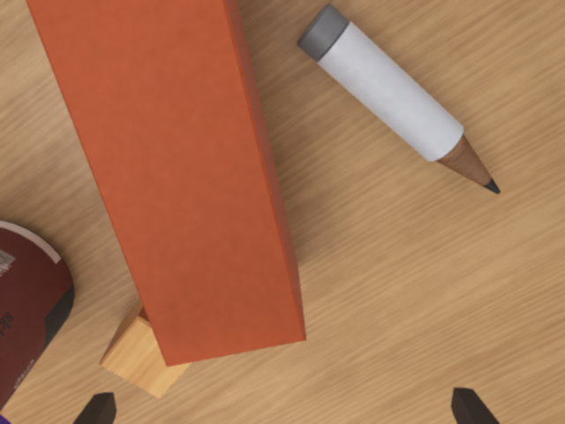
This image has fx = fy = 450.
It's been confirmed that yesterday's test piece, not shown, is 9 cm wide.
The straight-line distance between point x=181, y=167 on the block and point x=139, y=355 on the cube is 9.7 cm.
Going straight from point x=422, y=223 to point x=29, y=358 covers 17.2 cm.
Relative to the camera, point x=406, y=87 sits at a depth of 16.7 cm.
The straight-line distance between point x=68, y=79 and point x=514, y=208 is 18.6 cm.
